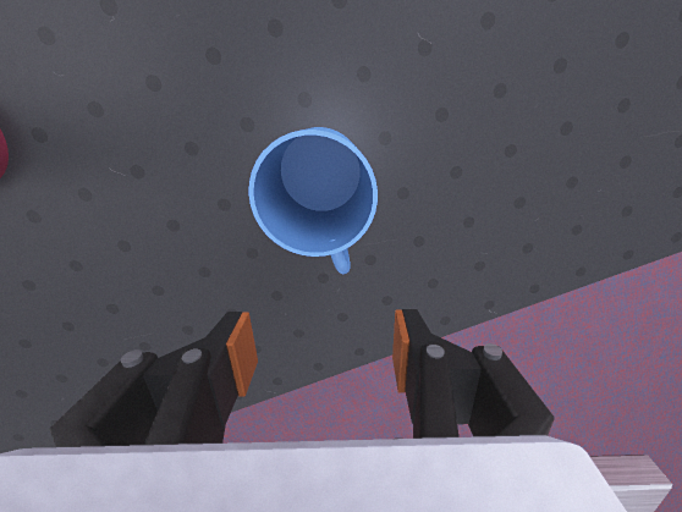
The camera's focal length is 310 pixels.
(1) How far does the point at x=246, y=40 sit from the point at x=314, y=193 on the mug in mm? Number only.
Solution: 138
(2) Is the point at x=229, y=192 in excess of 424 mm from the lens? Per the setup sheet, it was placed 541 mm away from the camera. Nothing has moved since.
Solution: Yes.
